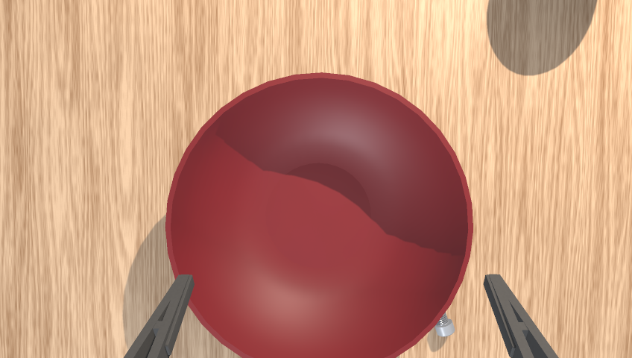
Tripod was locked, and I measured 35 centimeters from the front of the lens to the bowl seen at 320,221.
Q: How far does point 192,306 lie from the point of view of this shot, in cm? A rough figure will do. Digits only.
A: 30
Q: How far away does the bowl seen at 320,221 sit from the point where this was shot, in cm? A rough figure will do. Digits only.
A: 35
